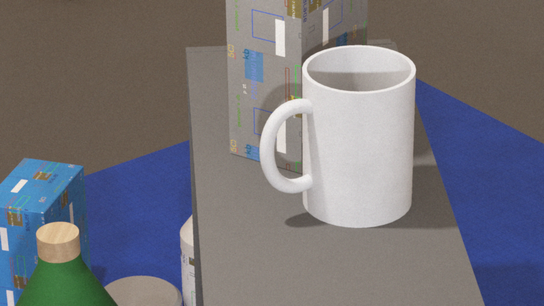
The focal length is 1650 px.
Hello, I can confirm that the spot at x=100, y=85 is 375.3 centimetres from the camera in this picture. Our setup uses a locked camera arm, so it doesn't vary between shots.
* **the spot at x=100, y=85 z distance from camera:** 375.3 centimetres
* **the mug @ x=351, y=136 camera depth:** 110.2 centimetres
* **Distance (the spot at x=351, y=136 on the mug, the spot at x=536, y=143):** 87.2 centimetres
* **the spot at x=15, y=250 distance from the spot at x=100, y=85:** 226 centimetres
